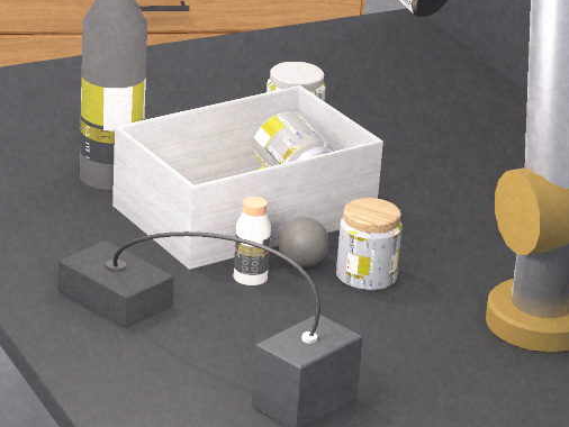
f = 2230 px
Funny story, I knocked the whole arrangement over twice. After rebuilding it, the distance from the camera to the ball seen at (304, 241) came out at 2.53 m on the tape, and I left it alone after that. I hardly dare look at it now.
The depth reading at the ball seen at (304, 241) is 2.53 m.
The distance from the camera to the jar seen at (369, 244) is 2.49 m.
